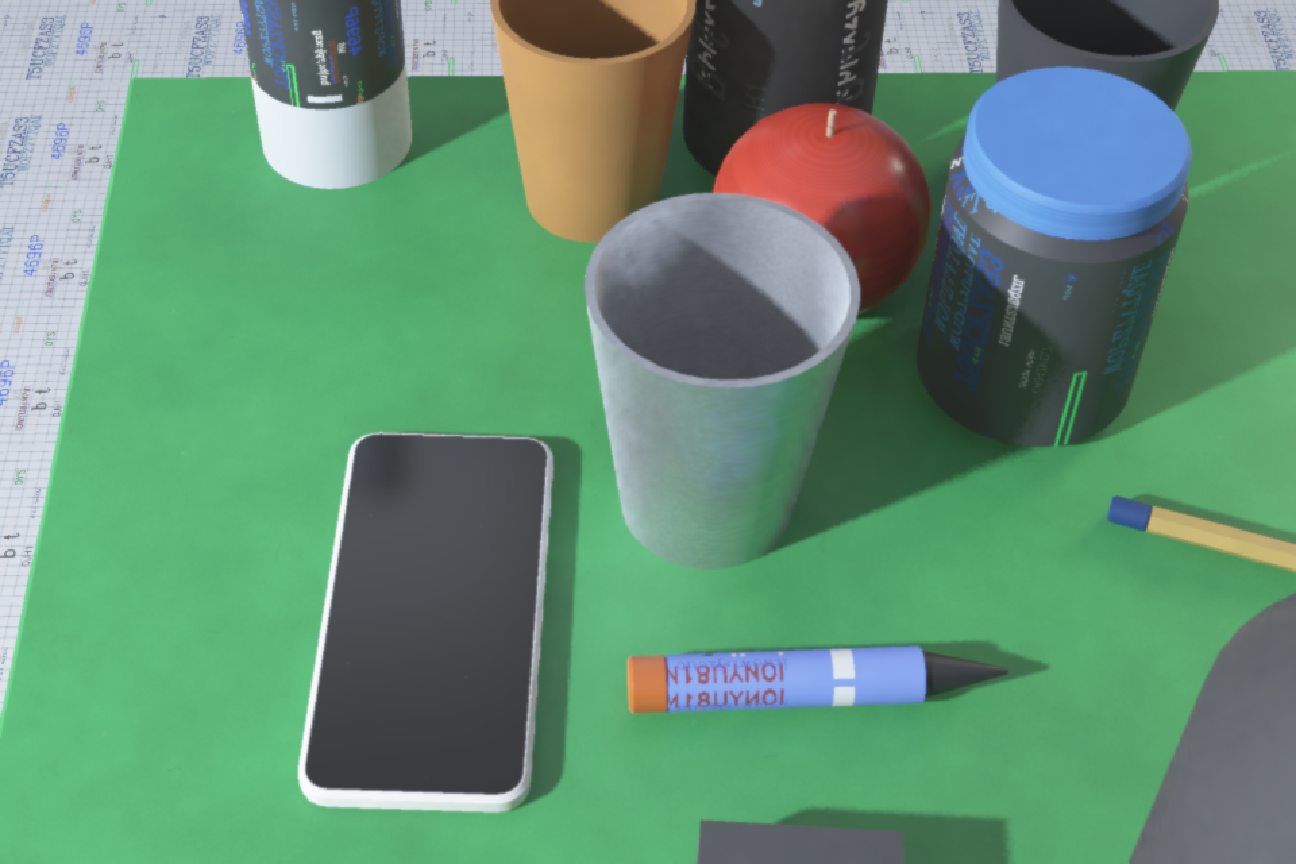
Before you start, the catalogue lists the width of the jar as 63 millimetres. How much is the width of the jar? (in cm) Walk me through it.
Physical span = 6.3 cm, as given
So the width is 6.3 cm.
